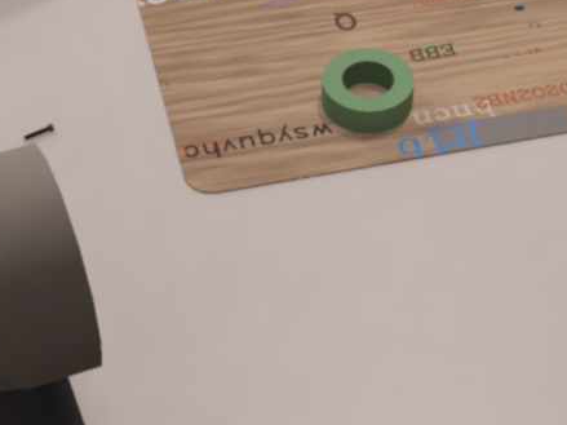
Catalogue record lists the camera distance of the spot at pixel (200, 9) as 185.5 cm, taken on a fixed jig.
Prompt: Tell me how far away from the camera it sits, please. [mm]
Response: 1855

